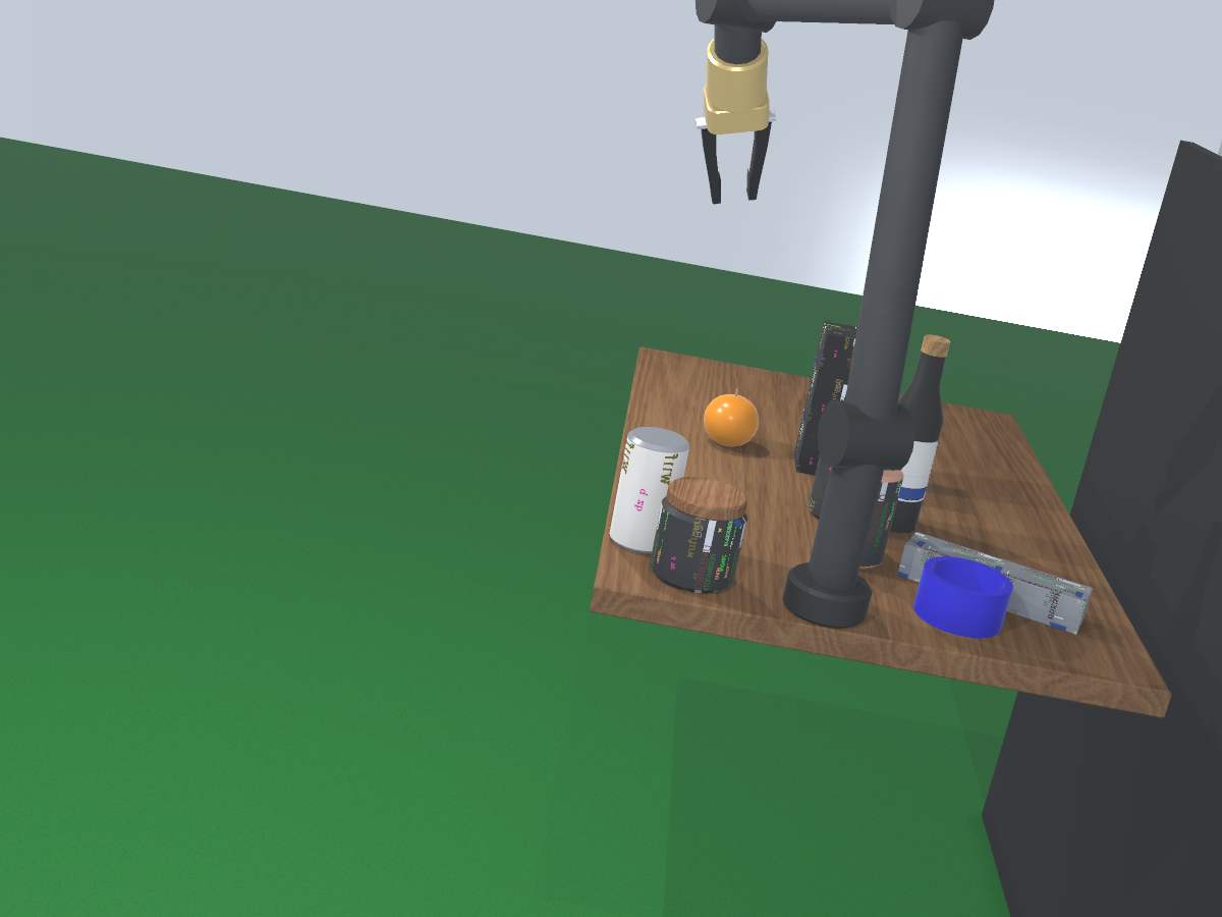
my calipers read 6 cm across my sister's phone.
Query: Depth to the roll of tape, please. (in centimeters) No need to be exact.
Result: That's 158 cm.
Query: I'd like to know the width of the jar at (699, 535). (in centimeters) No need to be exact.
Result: Roughly 9 cm.
